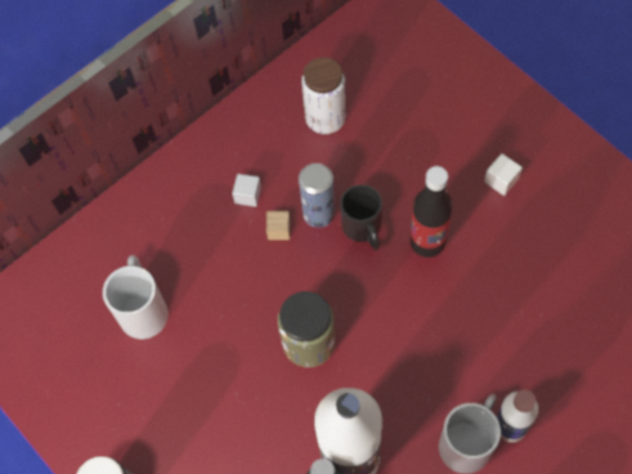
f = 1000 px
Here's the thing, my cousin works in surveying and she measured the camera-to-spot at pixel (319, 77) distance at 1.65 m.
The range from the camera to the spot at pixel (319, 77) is 1.65 m.
